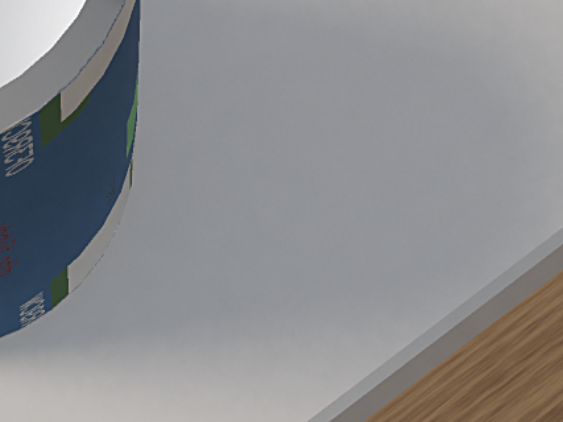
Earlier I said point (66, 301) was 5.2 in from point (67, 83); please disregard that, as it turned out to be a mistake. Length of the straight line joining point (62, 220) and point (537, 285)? Somewhere around 4.4 in.
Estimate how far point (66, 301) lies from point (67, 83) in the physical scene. That's roughly 4.2 in.
